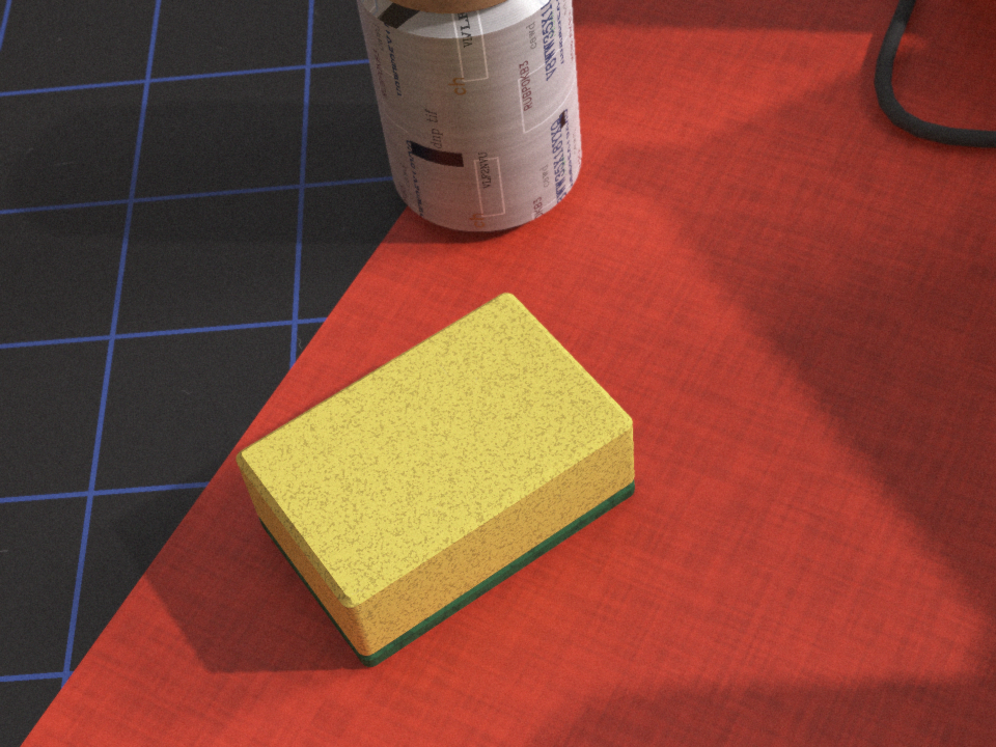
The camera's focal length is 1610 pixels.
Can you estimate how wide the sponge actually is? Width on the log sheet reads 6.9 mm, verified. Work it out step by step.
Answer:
6.9 mm can't be right, so I'll go by the picture.
Distance from the camera ≈ 44.8 cm
Edges: (377, 368), (513, 573)
Span in the image = √((513 - 377)² + (573 - 368)²) = 246 px
Physical span = distance from the camera · span in the image / focal length = 44.8 · 246 / 1610 = 6.8 cm
